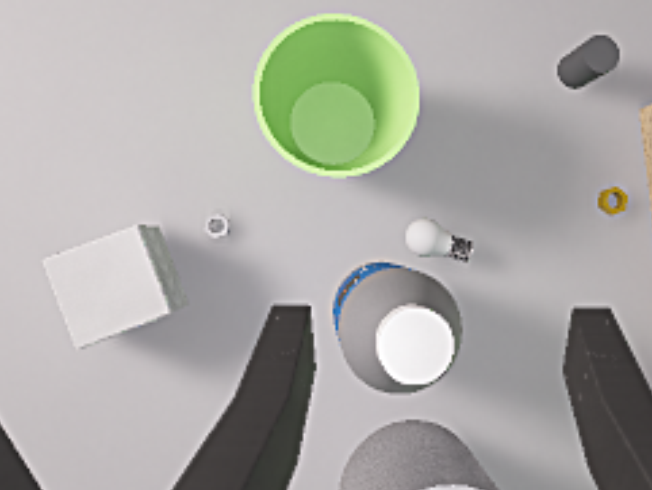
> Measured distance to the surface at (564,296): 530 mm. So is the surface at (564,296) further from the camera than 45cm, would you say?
yep
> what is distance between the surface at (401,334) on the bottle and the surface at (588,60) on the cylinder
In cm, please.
I get 28.2cm.
